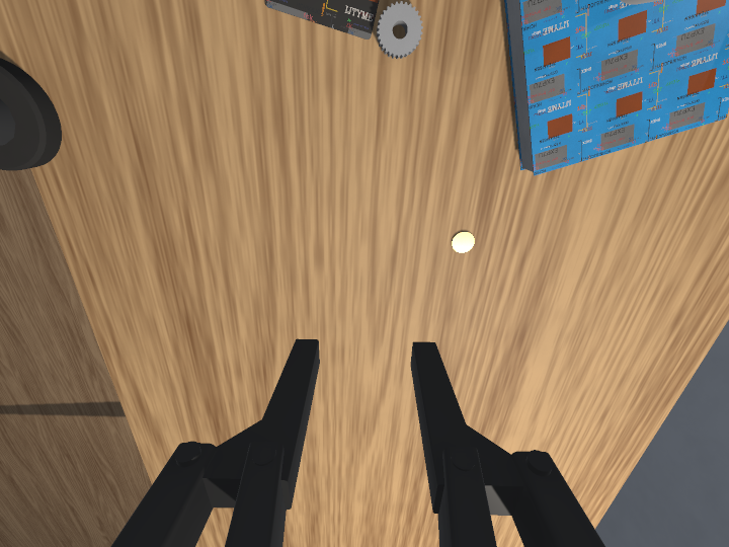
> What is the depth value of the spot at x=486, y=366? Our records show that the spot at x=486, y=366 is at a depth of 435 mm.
435 mm
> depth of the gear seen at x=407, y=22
about 259 mm
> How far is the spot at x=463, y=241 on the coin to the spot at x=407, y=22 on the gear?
about 198 mm
